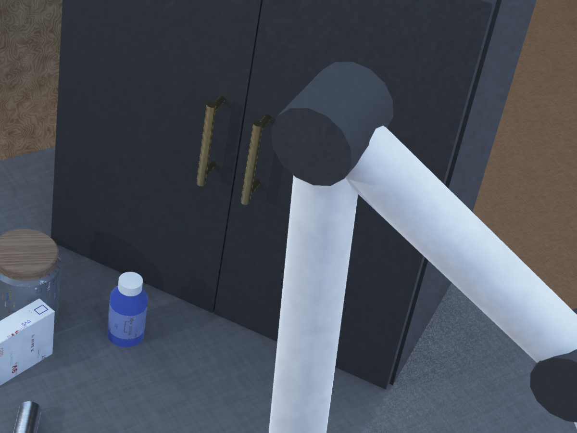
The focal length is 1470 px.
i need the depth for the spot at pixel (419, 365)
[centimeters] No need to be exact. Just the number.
193
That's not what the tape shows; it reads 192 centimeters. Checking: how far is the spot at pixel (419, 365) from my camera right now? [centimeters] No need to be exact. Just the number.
192
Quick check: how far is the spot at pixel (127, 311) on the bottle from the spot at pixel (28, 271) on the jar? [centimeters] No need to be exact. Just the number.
13
